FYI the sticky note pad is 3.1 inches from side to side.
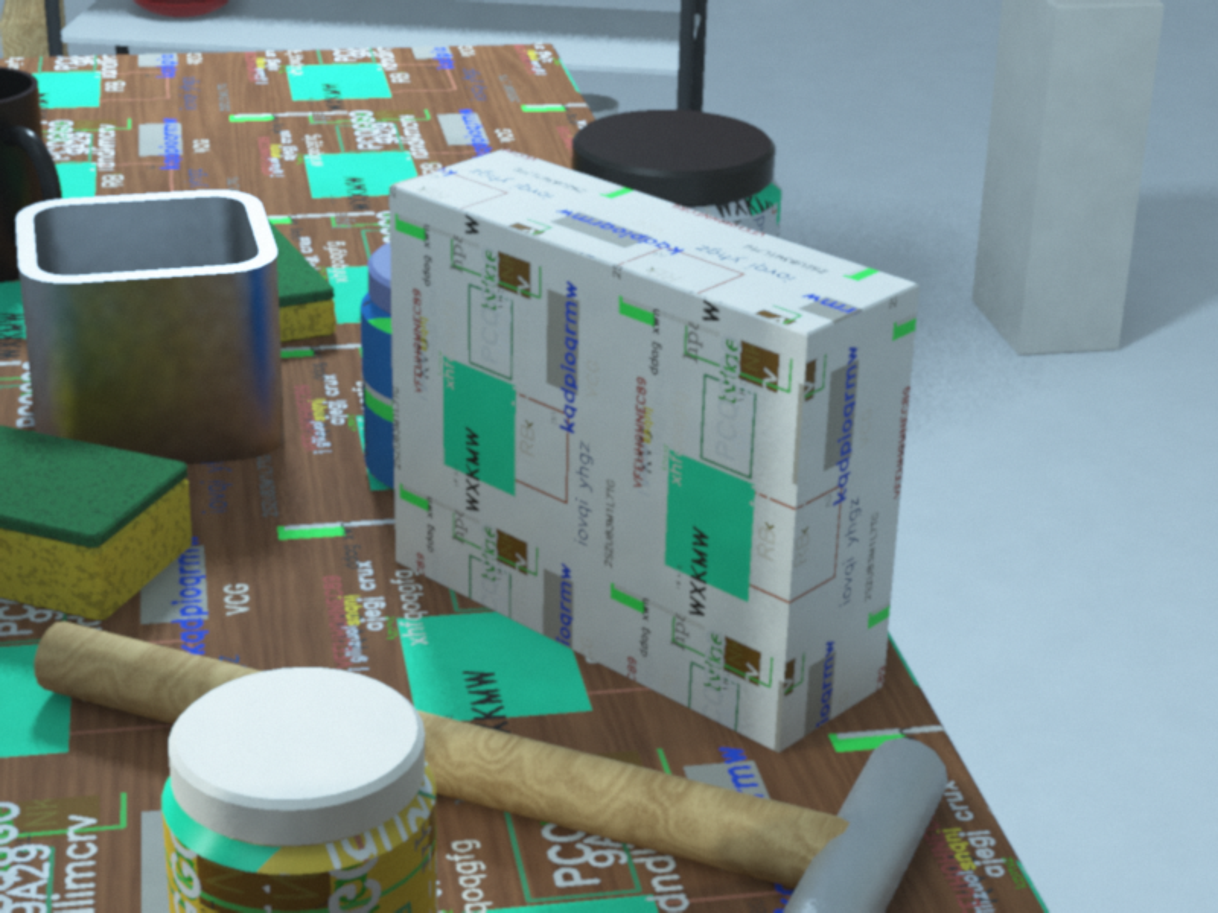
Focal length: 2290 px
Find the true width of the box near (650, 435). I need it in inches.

8 inches

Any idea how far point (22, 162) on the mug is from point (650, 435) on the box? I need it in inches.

19.4 inches

